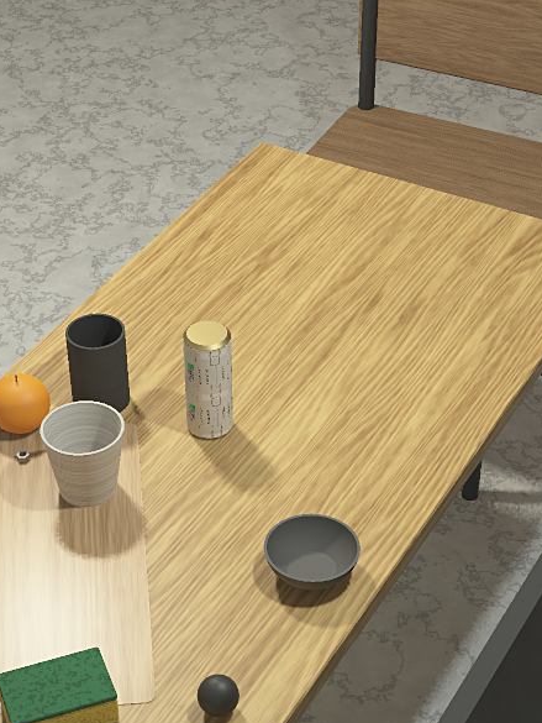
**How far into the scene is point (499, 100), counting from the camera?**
Around 3.7m.

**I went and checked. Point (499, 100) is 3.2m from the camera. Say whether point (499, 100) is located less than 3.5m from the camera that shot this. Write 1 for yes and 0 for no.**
1

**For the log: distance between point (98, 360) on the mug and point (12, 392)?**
Around 0.1m.

